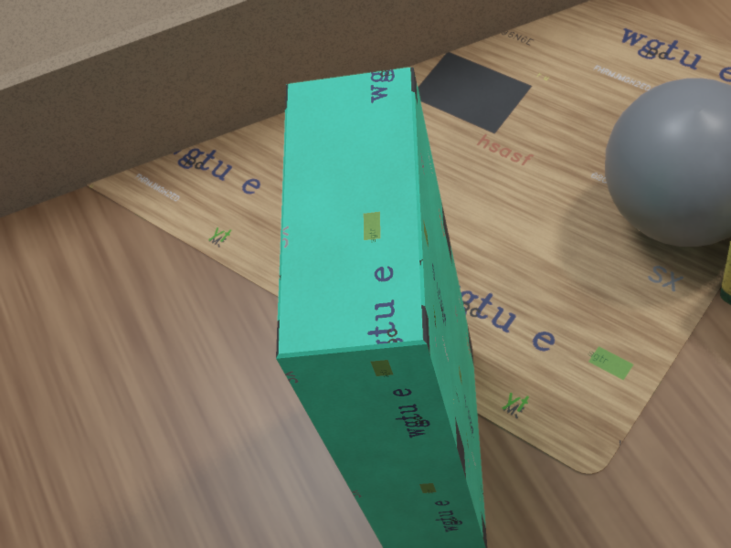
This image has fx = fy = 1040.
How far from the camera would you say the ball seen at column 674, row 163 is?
About 38.6 centimetres.

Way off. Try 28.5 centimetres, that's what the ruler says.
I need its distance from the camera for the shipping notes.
28.5 centimetres.

